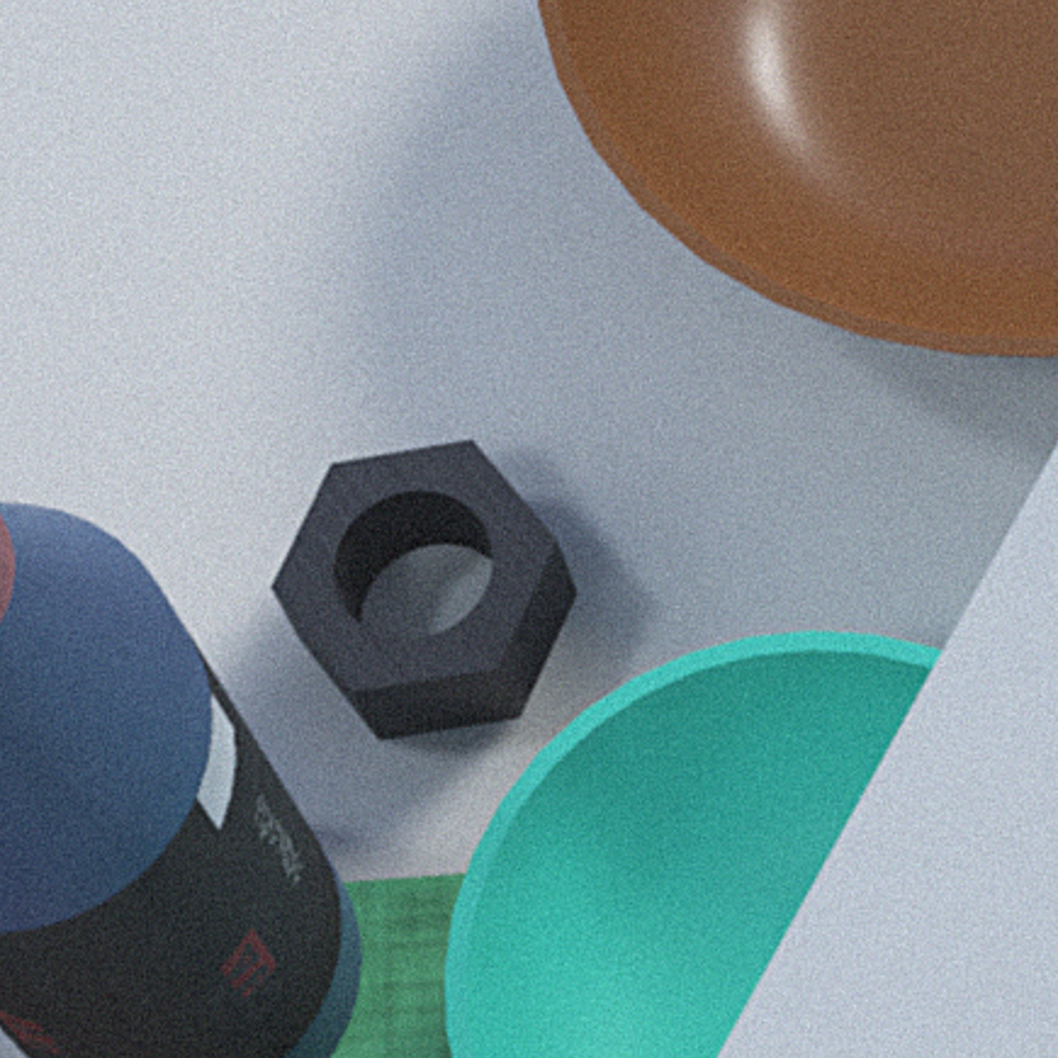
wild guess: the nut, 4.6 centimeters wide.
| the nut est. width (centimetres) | 3.9 |
